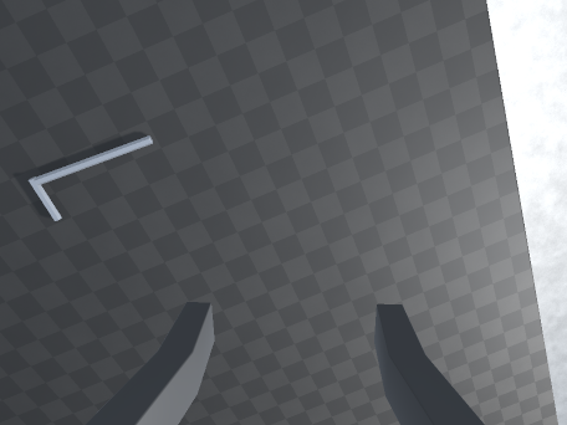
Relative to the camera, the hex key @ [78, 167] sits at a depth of 30.4 centimetres.
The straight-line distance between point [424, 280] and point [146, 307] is 22.4 centimetres.
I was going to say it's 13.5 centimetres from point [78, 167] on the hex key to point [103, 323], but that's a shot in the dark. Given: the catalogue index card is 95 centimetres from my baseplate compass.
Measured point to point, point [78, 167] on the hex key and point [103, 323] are 12.9 centimetres apart.
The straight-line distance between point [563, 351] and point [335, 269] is 141.3 centimetres.
